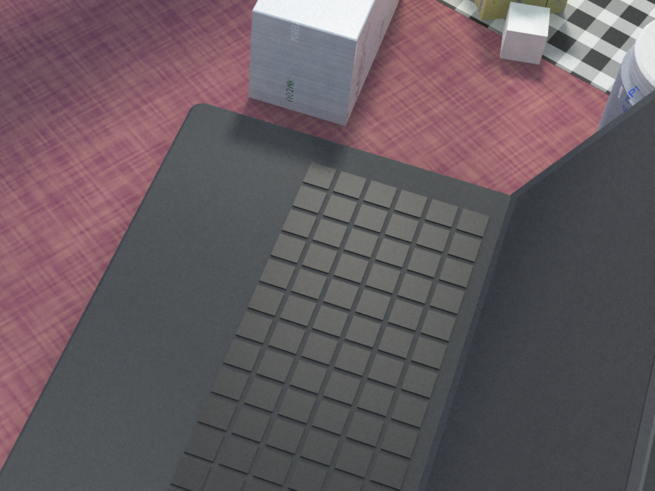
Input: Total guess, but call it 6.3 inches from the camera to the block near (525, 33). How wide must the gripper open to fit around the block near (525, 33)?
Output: approx. 1.1 inches
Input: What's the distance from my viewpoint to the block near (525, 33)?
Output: approx. 34 inches
